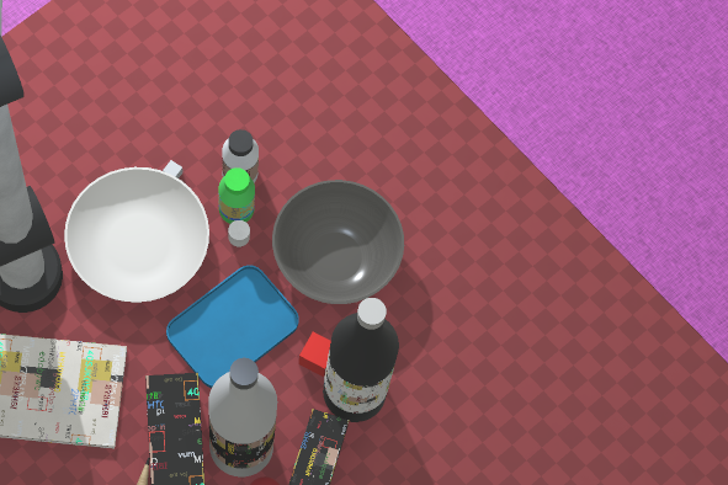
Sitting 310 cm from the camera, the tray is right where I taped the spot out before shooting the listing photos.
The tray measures 18 cm across.
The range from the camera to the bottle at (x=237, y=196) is 307 cm.
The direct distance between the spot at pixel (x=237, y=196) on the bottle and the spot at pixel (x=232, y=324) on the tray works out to 20 cm.
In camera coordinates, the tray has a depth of 310 cm.
